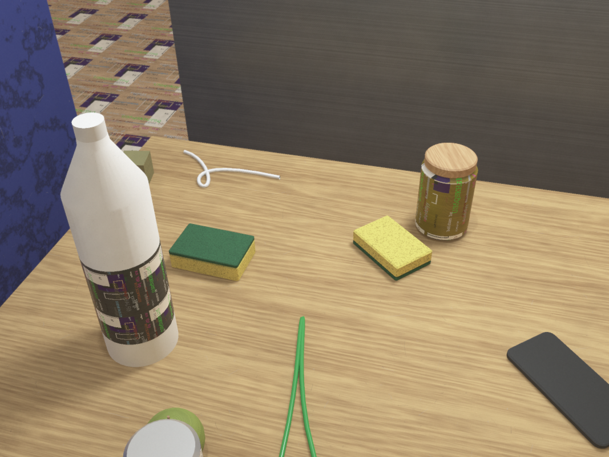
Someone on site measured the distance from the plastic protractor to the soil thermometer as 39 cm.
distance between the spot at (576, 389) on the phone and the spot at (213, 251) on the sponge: 49 cm.
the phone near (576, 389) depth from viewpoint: 74 cm.
